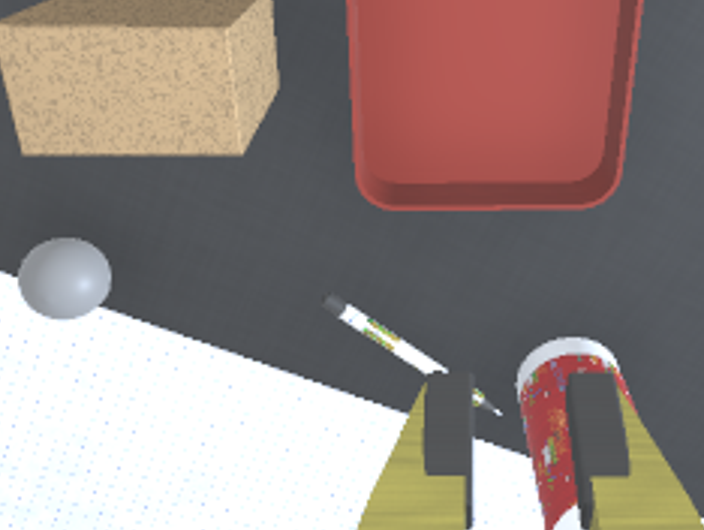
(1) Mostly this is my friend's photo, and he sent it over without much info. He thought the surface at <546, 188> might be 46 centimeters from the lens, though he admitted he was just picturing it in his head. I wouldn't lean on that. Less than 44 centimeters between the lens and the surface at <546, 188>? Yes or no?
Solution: yes
